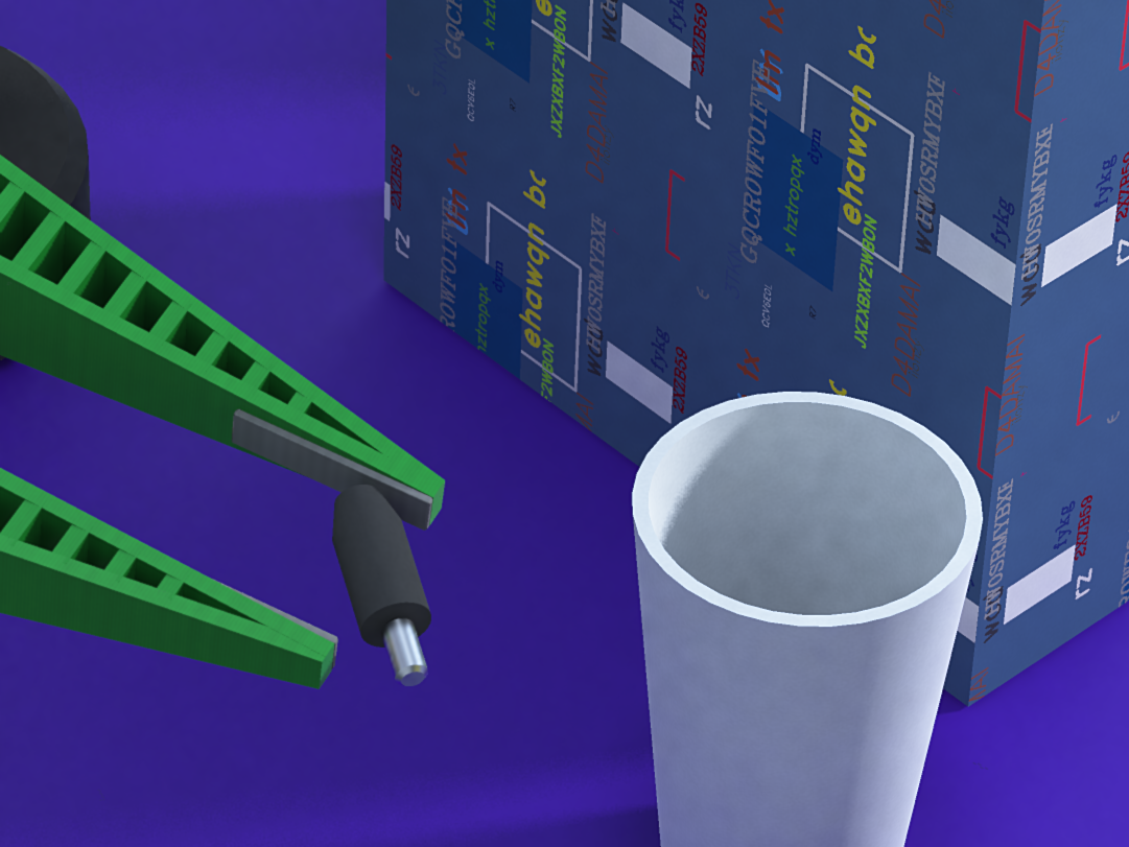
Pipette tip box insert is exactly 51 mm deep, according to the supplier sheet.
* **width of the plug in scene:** 12 mm.
